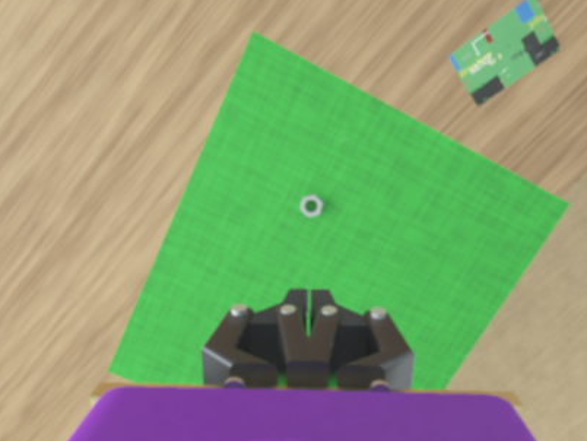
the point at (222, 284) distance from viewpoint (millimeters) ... 398
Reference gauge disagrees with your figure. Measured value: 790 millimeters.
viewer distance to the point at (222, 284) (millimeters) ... 790
